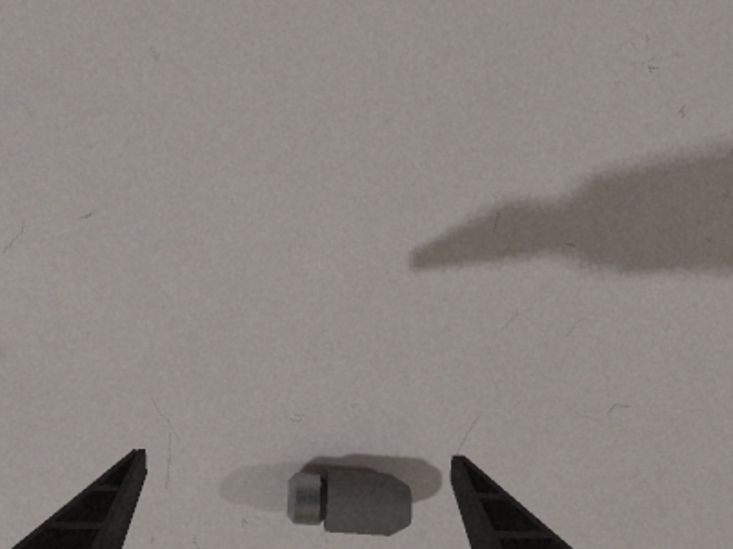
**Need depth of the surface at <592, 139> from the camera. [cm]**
21 cm

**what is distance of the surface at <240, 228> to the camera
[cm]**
21 cm

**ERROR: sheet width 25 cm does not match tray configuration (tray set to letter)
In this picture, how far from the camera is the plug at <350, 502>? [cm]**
22 cm

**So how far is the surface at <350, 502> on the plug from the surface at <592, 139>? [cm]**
15 cm

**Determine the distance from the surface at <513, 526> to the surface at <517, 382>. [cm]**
11 cm

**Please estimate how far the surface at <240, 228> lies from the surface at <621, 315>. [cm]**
14 cm

